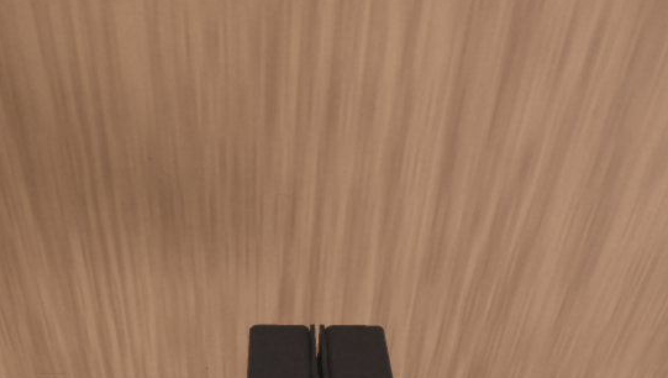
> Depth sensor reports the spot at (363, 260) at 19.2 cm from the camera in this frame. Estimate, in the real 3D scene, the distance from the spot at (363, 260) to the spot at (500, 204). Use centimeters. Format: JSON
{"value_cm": 4.3}
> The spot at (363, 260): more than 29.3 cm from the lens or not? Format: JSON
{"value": false}
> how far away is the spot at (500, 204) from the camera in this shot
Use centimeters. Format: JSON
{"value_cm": 18.4}
